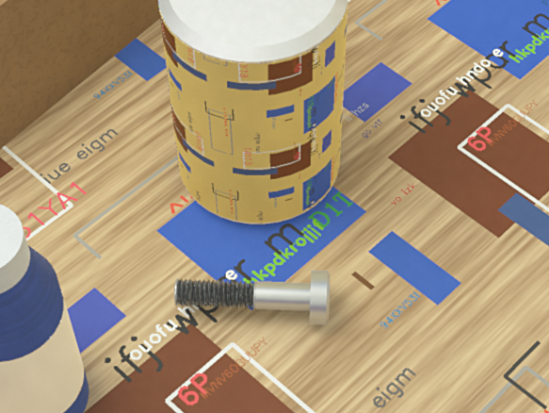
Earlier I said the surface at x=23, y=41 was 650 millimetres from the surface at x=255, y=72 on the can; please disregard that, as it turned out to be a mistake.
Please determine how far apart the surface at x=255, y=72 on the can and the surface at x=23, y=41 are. 135 millimetres.
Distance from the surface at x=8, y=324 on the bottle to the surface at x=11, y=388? 38 millimetres.
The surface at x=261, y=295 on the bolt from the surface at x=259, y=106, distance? 80 millimetres.
